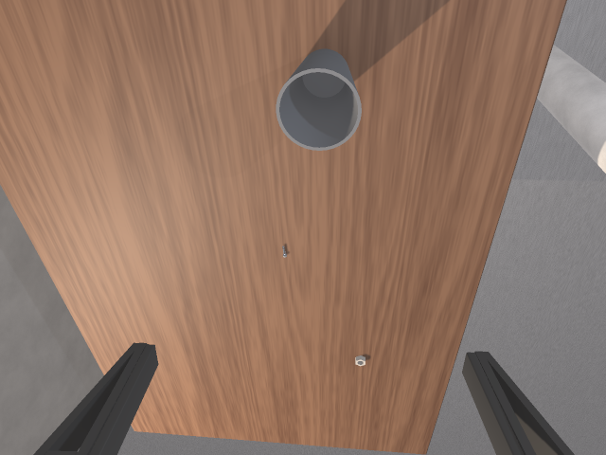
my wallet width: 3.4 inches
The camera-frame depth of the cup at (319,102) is 17.4 inches.
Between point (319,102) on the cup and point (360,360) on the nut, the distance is 17.8 inches.
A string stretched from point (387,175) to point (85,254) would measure 17.9 inches.
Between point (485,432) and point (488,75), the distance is 102.8 inches.
